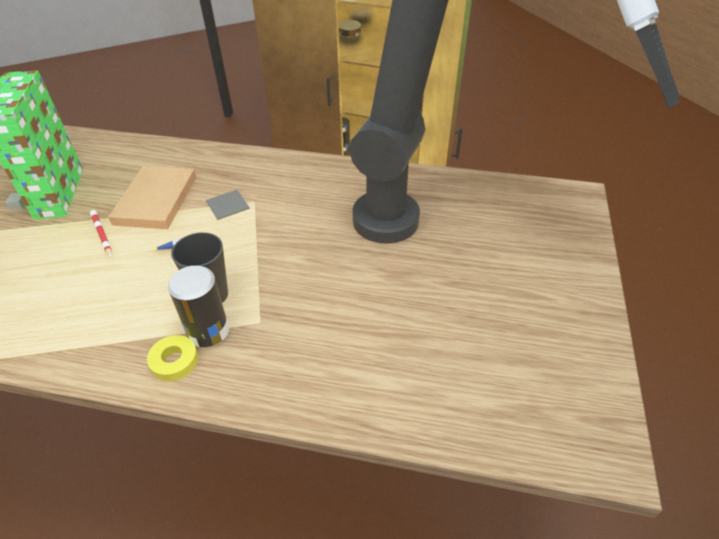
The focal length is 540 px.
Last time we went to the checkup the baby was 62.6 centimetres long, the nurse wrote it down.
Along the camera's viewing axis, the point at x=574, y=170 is 238.7 centimetres out.
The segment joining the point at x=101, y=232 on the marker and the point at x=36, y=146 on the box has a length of 18.8 centimetres.
